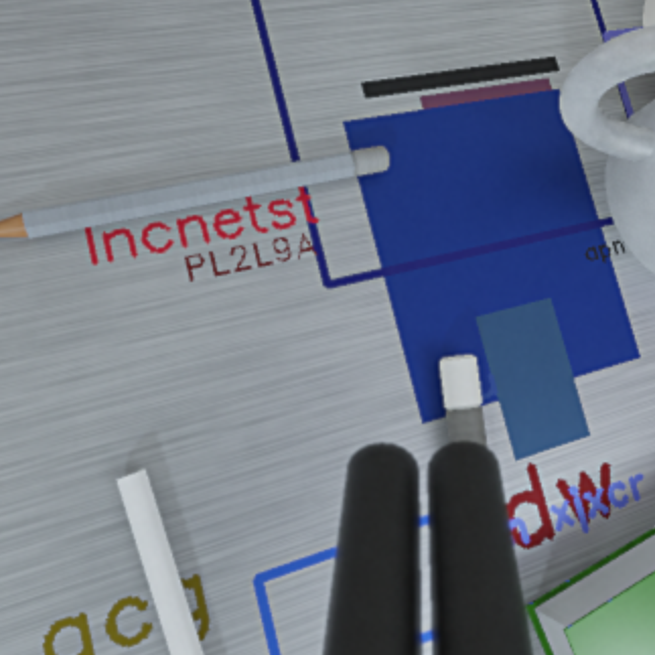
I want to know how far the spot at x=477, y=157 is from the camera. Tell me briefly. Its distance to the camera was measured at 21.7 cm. 21.7 cm from the camera.
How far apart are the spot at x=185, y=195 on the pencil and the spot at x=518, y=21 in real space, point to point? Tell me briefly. Straight line: 12.6 cm.
